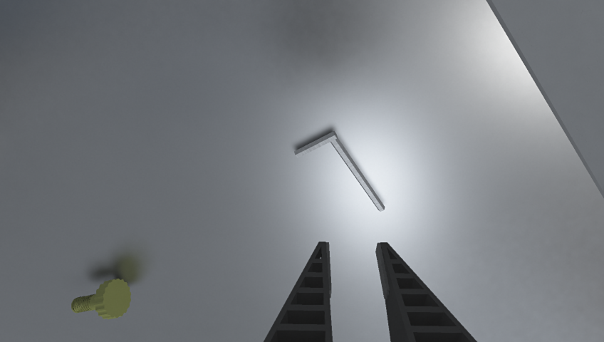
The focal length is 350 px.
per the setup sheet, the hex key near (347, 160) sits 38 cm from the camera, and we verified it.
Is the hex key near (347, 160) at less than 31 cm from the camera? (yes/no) no
